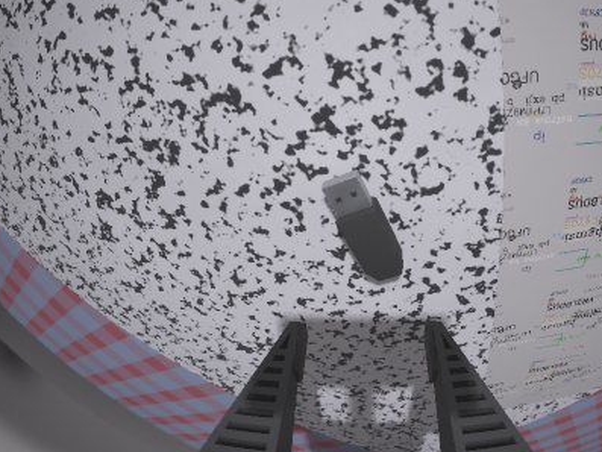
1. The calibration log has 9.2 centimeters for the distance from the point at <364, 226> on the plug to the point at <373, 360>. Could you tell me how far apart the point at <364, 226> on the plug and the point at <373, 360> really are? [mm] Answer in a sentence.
It's 92 millimeters.
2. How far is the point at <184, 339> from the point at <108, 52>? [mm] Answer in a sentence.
I get 150 millimeters.
